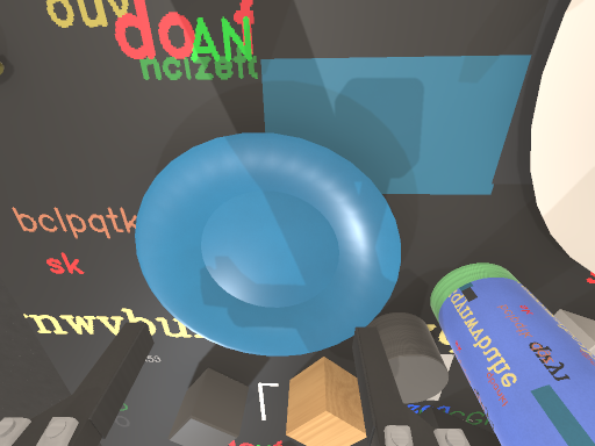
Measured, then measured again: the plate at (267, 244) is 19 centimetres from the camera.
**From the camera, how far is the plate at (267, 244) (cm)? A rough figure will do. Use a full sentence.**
The camera sees the plate at (267, 244) at a depth of 19 centimetres.

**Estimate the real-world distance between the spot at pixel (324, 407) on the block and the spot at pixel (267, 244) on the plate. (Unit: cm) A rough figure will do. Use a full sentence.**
The 3D distance between the spot at pixel (324, 407) on the block and the spot at pixel (267, 244) on the plate comes to 13 centimetres.

